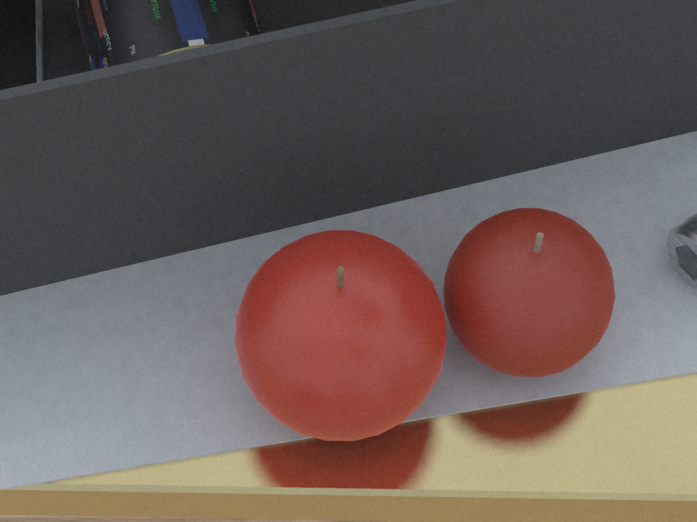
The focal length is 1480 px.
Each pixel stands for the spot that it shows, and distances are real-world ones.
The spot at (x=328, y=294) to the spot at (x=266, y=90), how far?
8.1 centimetres.
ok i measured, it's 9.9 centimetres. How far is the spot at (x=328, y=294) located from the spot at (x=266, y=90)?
9.9 centimetres.
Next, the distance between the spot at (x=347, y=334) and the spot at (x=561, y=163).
20.7 centimetres.
